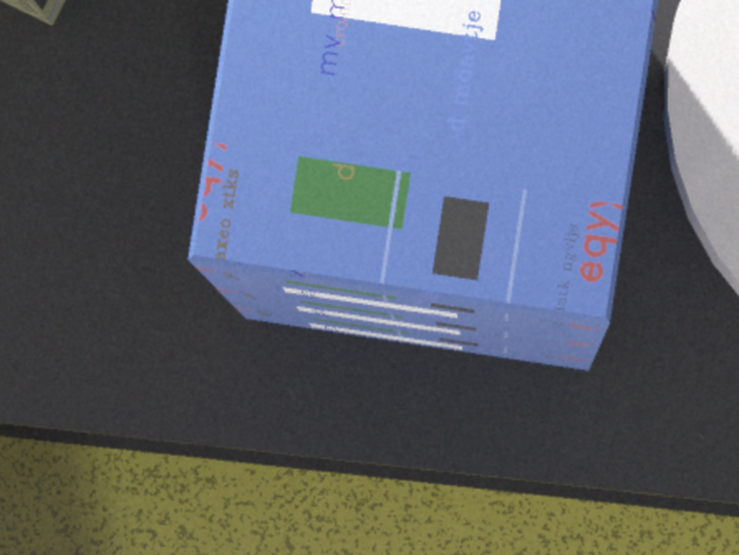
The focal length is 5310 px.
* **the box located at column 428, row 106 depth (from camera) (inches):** 33.3
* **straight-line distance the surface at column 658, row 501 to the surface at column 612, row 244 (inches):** 14.3
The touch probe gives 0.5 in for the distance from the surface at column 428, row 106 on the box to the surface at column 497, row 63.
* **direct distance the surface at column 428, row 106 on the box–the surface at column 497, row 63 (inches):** 0.5
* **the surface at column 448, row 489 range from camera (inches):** 46.5
